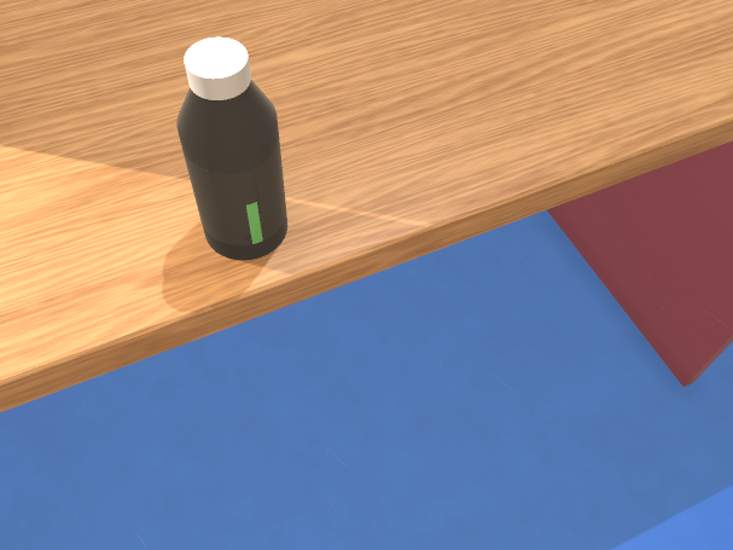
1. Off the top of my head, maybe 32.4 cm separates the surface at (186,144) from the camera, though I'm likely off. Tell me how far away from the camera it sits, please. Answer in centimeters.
~35.5 cm
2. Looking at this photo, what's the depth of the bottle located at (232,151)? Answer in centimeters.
~35 cm
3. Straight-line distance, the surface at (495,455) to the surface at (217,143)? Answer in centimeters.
~84.4 cm
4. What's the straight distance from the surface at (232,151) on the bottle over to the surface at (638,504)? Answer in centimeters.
~91.9 cm
